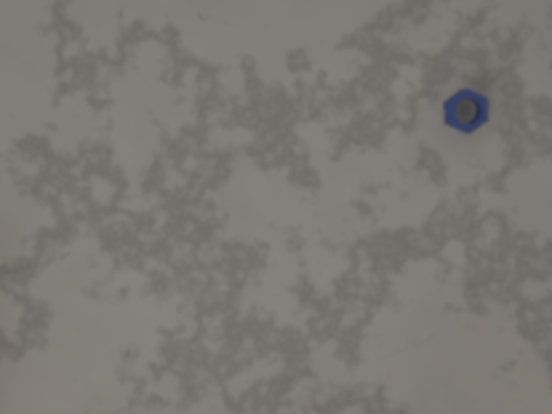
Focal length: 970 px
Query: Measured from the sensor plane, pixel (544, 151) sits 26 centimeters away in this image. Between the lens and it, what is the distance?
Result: The depth is 26 centimeters.
